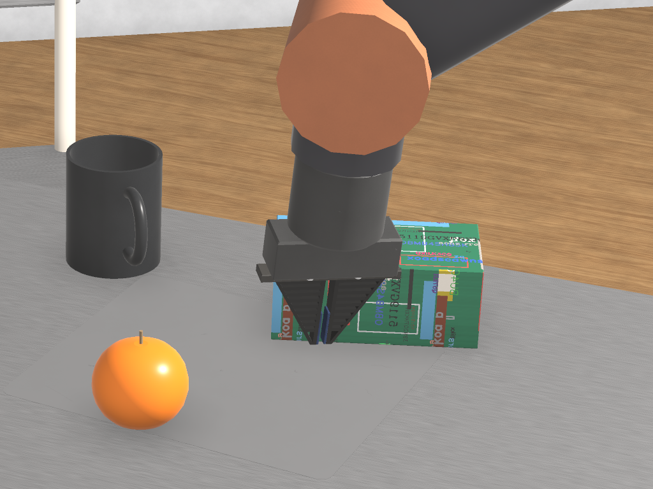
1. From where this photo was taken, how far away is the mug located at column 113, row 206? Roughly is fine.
Approximately 1.9 meters
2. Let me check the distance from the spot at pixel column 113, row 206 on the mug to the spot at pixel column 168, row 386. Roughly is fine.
Approximately 0.3 meters
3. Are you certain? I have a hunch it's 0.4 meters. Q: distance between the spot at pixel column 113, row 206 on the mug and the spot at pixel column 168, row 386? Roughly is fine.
Approximately 0.3 meters
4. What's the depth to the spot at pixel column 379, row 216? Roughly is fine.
Approximately 1.6 meters
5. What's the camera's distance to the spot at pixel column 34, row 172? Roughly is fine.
Approximately 3.2 meters
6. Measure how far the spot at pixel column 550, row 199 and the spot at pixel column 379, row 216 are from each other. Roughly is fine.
Approximately 2.7 meters
